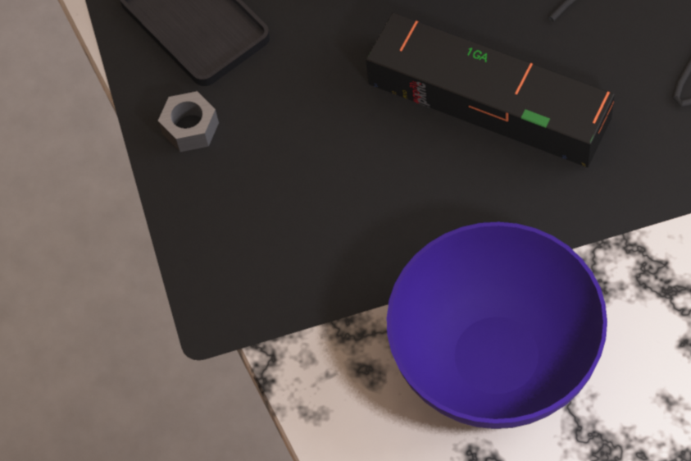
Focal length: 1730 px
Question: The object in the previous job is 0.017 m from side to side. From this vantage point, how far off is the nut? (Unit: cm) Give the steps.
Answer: Actual size ≈ 4.3 cm
Edge pixels: (161, 127), (216, 116)
Apparent size = √((216 - 161)² + (127 - 116)²) = 56 px
Distance from the camera = focal length · actual size / apparent size = 1730 · 4.3 / 56 = 132.8 cm
